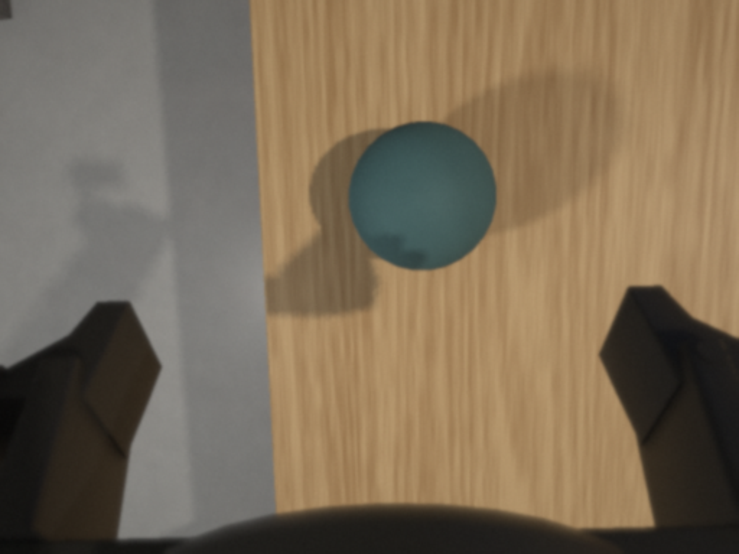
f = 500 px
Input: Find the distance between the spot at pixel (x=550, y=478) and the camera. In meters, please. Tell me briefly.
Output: 0.27 m from the camera.
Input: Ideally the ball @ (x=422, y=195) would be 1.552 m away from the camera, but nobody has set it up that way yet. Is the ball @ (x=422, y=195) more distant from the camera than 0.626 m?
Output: Nope.
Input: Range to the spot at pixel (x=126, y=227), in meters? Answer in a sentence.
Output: The spot at pixel (x=126, y=227) sits about 1.213 m away.
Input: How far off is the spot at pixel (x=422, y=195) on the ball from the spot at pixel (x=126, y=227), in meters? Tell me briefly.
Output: 1.188 m
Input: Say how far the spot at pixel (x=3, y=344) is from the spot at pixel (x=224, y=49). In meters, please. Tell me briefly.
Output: Roughly 0.983 m in a straight line.
